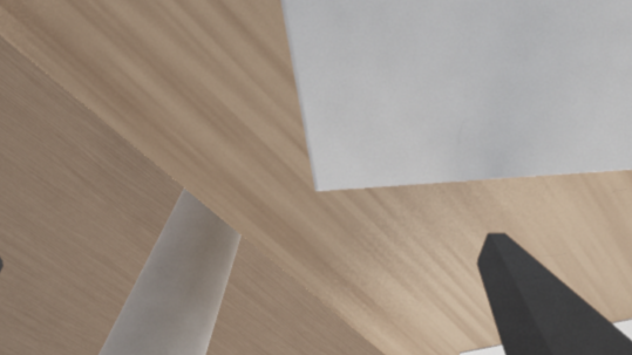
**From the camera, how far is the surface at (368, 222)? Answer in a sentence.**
Seen from the camera, the surface at (368, 222) lies at a depth of 21 cm.

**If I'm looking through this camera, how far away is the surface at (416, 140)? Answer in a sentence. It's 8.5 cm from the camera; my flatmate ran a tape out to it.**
Measured from the camera, the surface at (416, 140) is 8.5 cm away.

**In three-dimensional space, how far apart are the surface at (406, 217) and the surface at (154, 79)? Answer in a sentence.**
Taking depth into account, the surface at (406, 217) and the surface at (154, 79) are 12.3 cm apart.

